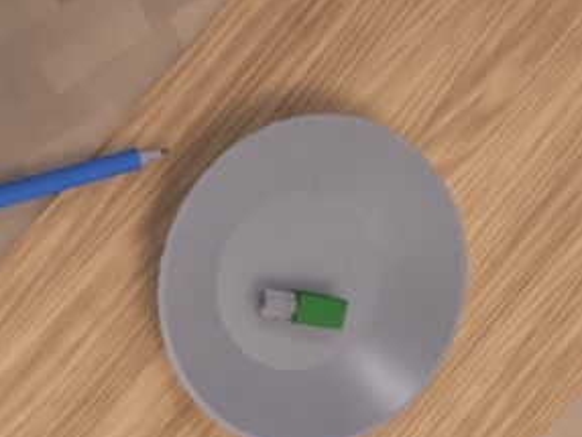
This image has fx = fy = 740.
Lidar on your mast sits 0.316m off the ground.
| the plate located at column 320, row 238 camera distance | 0.342m. |
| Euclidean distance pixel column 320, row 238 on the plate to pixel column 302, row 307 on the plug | 0.034m. |
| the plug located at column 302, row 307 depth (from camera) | 0.326m. |
